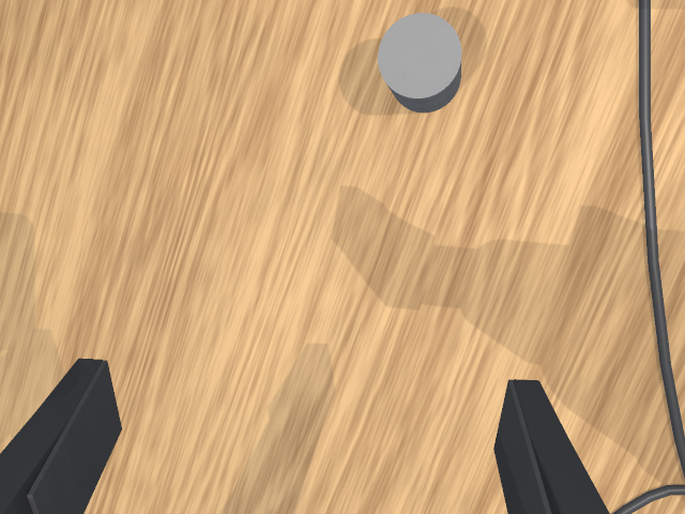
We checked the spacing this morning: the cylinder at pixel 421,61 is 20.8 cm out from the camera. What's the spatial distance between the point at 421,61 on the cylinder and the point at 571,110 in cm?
I get 6.8 cm.
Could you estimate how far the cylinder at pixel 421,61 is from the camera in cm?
Depth: 20.8 cm.
